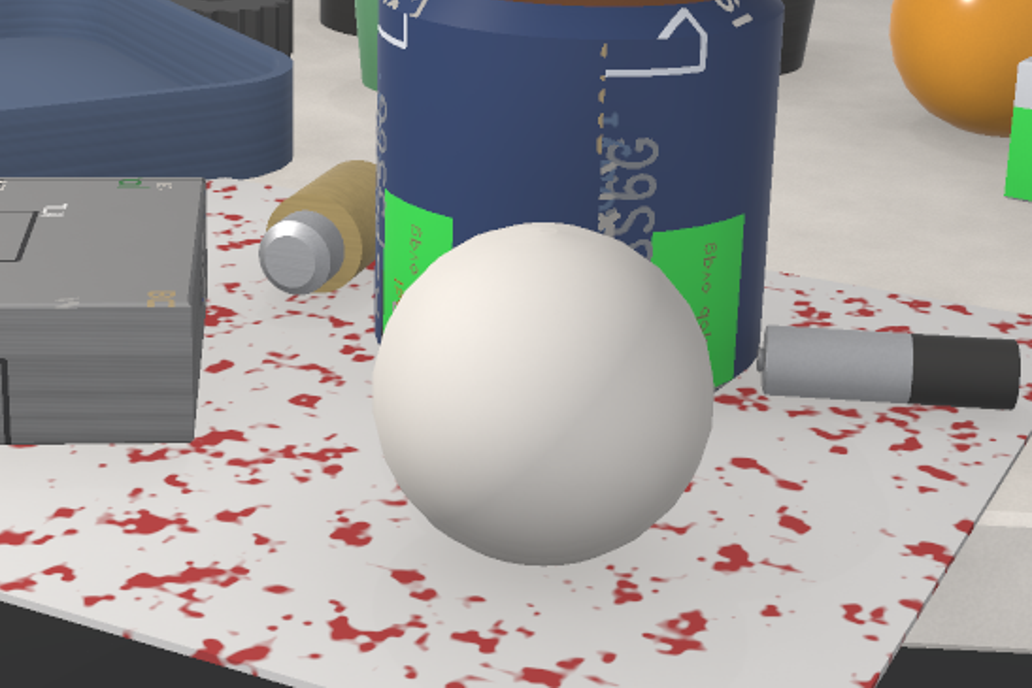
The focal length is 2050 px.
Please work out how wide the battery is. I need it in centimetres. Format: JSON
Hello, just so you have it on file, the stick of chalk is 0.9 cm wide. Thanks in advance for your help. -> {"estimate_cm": 1.4}
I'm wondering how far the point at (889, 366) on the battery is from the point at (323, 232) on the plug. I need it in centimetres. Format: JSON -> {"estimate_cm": 12.8}
